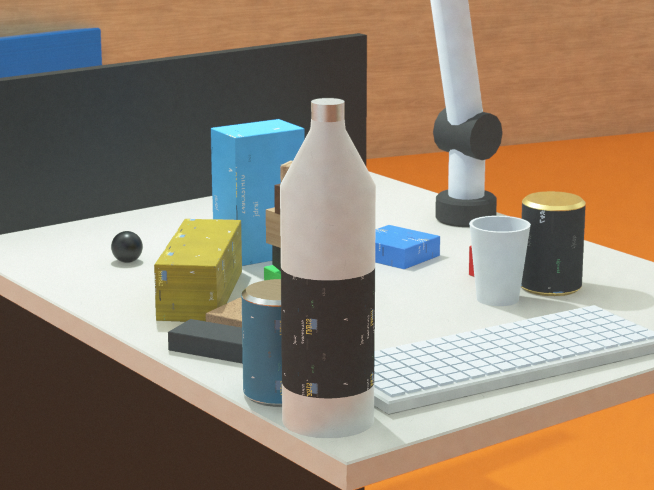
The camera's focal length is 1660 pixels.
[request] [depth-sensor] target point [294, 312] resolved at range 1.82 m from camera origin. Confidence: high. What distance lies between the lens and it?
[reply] 1.82 m
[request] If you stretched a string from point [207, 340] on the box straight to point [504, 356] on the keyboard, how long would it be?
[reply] roughly 0.37 m
